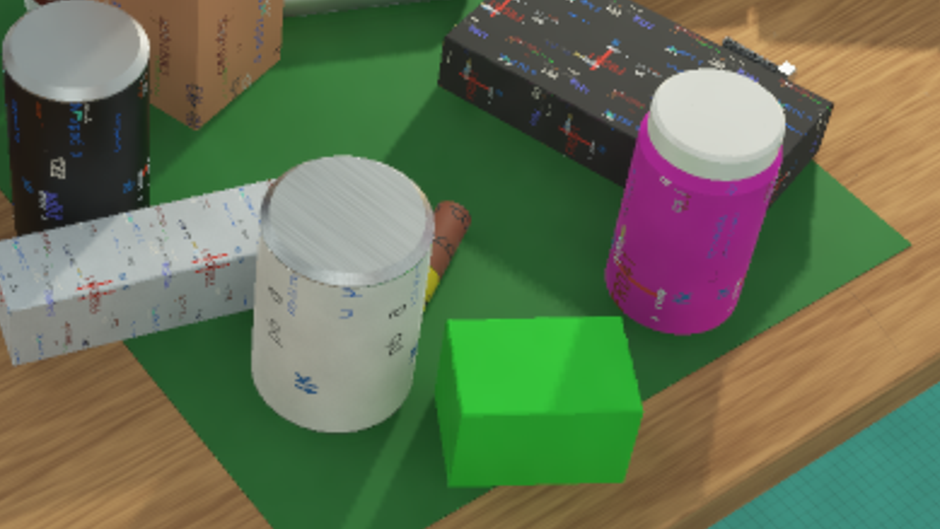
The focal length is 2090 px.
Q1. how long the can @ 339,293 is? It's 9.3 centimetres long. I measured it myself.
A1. Along its longest axis, the can @ 339,293 measures 9.3 centimetres.

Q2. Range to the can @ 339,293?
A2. The range from the camera to the can @ 339,293 is 64.9 centimetres.

